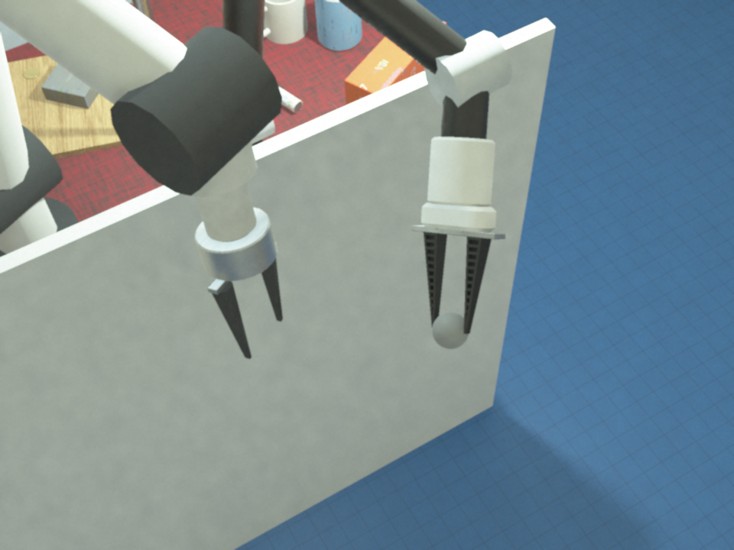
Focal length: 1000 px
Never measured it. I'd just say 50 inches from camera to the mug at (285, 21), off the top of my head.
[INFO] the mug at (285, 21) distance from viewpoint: 64.7 inches
